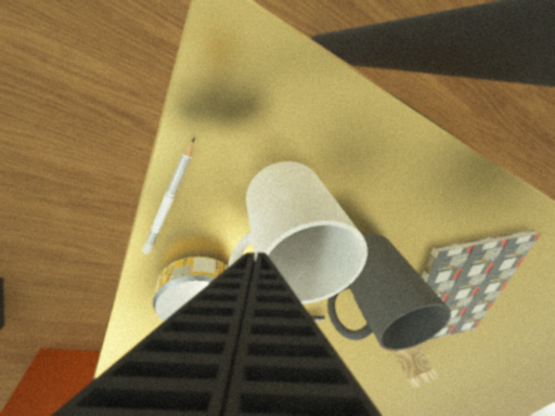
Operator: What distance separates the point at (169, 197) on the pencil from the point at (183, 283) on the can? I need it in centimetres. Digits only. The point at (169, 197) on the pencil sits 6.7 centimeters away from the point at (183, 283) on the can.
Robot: 6.7
